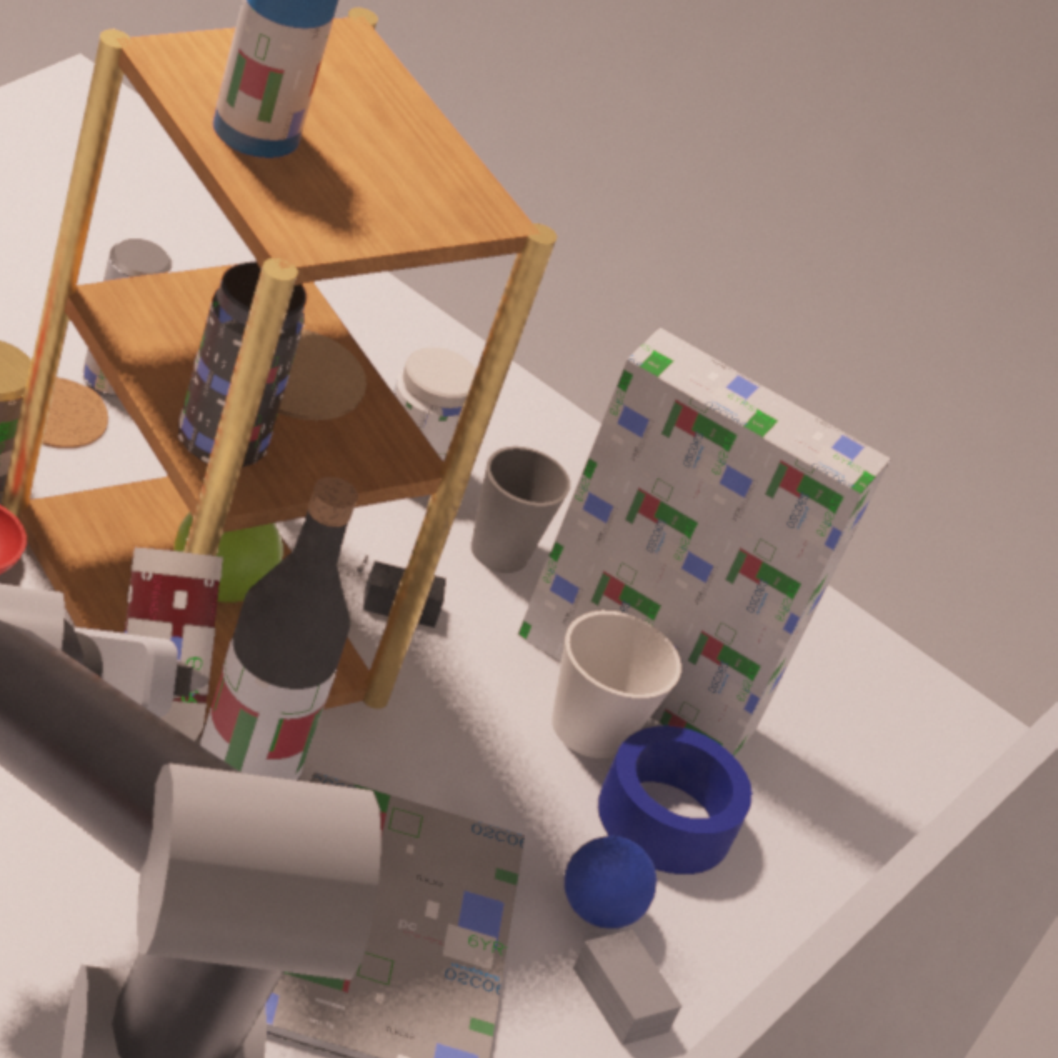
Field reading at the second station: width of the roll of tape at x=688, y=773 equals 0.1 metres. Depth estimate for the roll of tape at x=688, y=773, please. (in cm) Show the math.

Real span = 10.0 cm, as given
Opposite edges: (611, 766), (737, 832)
Span in the image = sqrt((737 - 611)^2 + (832 - 766)^2) = 142 px
Focal length: about 2730 px
Depth = focal length * real span / span in the image = 2730 * 10.0 / 142 = 192.3 cm
